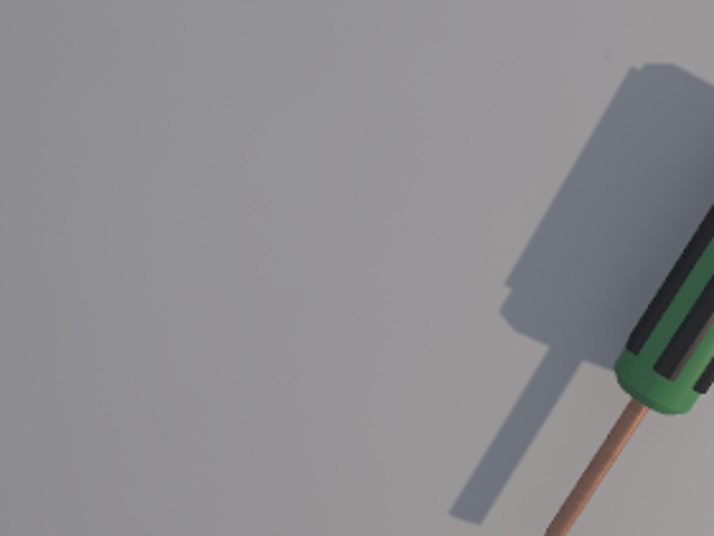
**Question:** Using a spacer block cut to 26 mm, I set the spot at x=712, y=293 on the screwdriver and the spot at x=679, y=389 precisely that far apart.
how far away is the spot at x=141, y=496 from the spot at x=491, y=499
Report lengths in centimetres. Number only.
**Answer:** 9.9

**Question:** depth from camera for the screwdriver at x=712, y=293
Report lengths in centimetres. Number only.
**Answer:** 25.2

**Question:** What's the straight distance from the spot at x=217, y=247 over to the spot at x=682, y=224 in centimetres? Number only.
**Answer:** 12

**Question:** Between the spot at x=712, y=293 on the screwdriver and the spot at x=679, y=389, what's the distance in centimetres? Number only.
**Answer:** 2.6

